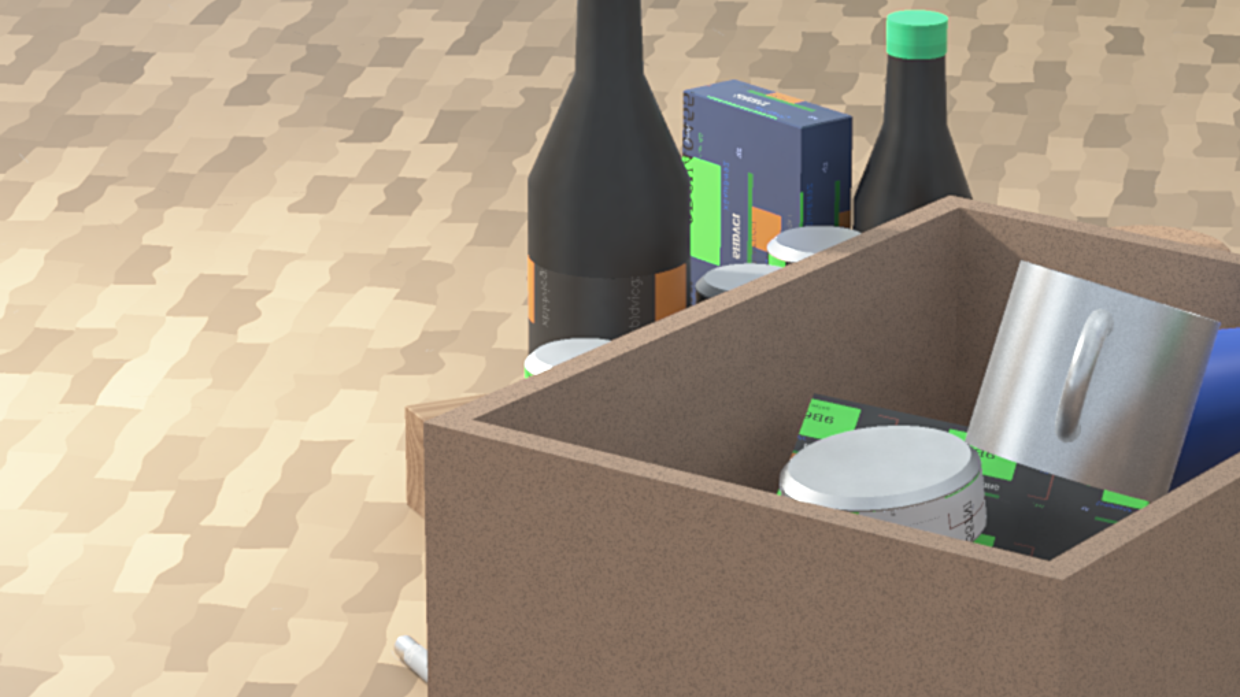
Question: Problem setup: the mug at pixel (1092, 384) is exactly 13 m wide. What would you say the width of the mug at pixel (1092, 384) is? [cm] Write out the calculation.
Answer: 13 m can't be right, so I'll go by the picture.
Distance ≈ 190.5 cm
Opposite edges: (992, 352), (1190, 415)
Apparent size = sqrt((1190 - 992)^2 + (415 - 352)^2) = 208 px
Focal length ≈ 4540 px
Real size = distance * apparent size / focal length = 190.5 * 208 / 4540 = 8.7 cm
